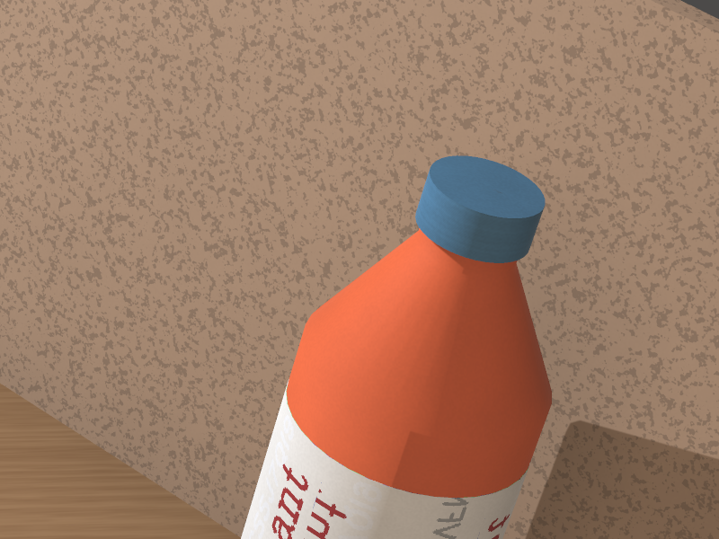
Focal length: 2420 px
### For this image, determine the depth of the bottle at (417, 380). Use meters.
0.598 m

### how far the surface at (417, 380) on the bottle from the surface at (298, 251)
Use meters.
0.118 m

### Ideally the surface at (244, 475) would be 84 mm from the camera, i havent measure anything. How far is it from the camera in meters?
0.743 m

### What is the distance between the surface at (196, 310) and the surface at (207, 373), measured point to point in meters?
0.02 m

